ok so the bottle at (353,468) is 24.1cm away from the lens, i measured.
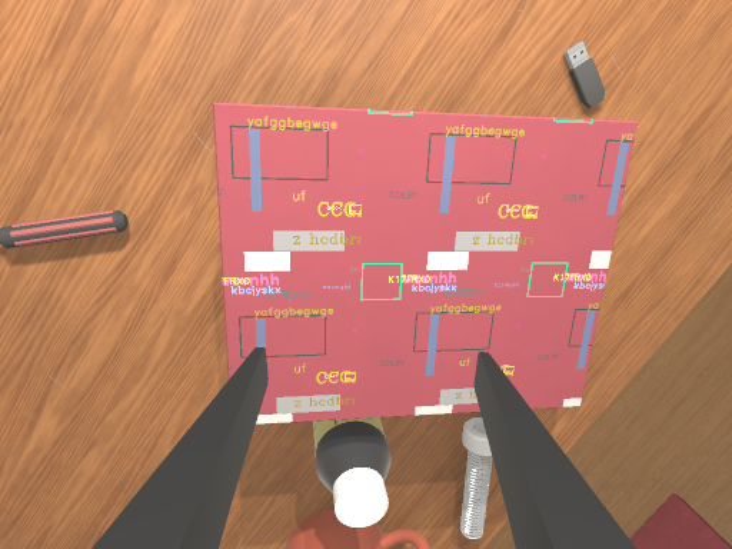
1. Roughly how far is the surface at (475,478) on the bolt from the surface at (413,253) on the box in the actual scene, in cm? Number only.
21
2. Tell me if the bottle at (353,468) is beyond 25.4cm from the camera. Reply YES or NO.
NO
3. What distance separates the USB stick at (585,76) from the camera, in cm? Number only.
27.7
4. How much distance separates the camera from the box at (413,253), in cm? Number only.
21
